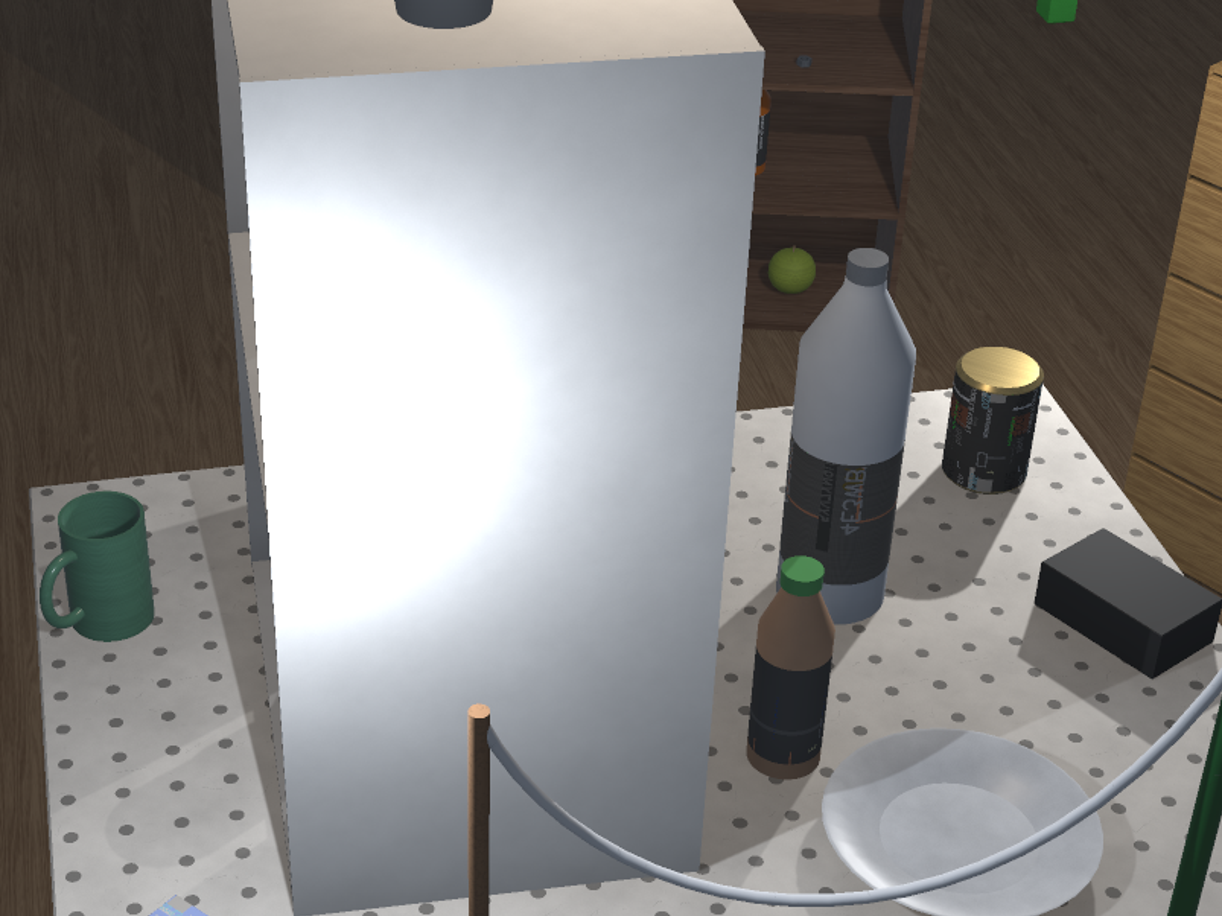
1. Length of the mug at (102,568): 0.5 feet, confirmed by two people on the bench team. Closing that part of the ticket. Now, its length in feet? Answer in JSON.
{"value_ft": 0.5}
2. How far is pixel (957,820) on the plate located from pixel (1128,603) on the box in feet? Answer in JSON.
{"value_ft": 1.1}
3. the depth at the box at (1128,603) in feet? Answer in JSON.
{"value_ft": 7.6}
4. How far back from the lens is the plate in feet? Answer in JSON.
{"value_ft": 7}
